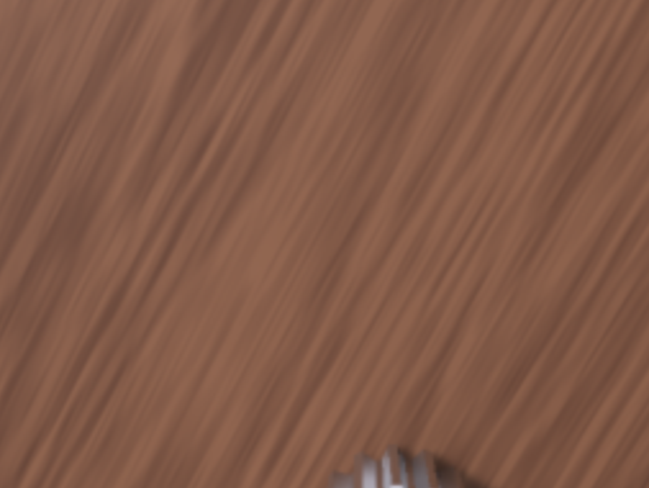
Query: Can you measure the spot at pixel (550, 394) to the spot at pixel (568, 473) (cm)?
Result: Roughly 1.2 cm in a straight line.
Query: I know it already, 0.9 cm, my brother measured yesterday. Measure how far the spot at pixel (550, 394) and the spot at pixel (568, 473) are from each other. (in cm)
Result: You said it's 0.9 cm.
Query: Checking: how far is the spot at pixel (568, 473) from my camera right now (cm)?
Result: The camera is 10.2 cm from the spot at pixel (568, 473).
